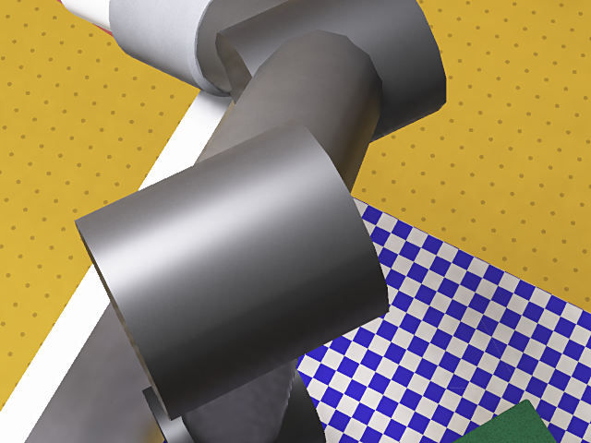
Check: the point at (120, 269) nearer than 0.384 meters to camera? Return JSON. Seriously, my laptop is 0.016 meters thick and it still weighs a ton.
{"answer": false}
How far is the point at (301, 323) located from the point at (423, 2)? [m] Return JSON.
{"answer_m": 1.532}
